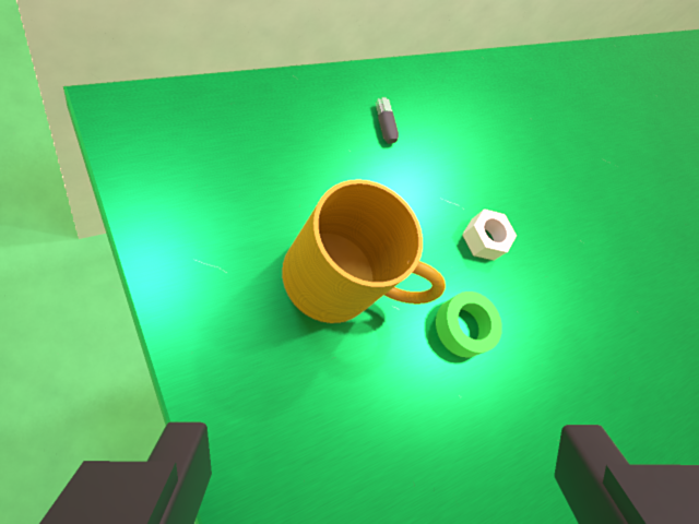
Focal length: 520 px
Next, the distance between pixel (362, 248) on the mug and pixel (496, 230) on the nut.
5.5 inches
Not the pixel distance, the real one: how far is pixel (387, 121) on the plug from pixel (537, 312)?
8.9 inches
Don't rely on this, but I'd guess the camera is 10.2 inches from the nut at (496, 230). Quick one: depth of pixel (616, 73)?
26.4 inches
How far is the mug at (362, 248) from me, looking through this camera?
17 inches
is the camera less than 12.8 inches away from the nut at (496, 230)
nope
